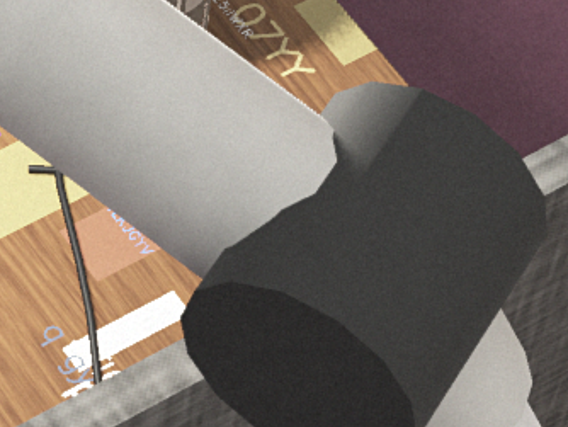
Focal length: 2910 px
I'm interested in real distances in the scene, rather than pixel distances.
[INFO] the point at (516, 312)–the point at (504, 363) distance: 11.5 inches.
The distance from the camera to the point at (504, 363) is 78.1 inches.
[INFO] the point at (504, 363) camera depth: 78.1 inches.
